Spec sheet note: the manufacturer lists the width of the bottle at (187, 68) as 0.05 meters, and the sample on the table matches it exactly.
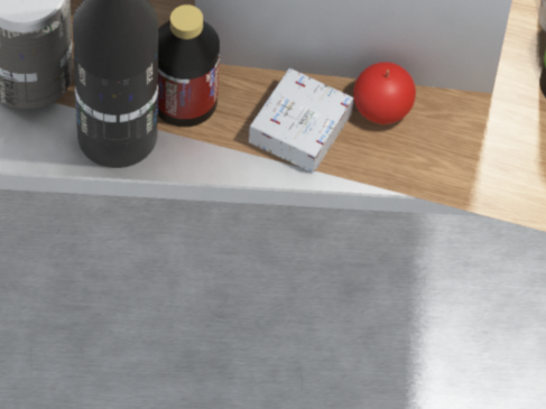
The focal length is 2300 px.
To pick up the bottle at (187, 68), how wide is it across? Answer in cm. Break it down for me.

True size ≈ 5.0 cm (your figure)
There's nothing to calculate: the width is 5.0 cm.
